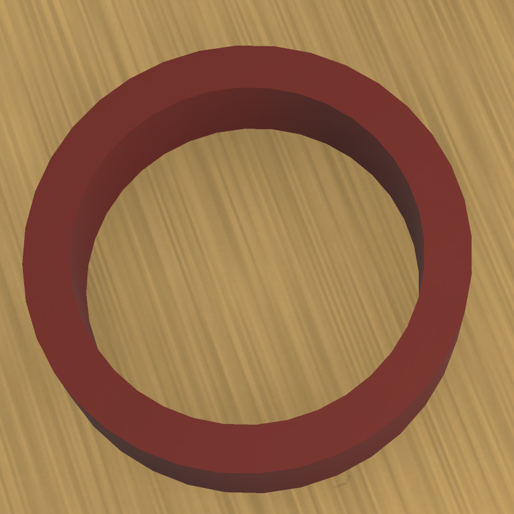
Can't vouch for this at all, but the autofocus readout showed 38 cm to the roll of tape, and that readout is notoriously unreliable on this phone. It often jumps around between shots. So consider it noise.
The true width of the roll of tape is 10 cm.
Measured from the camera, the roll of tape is 37 cm away.
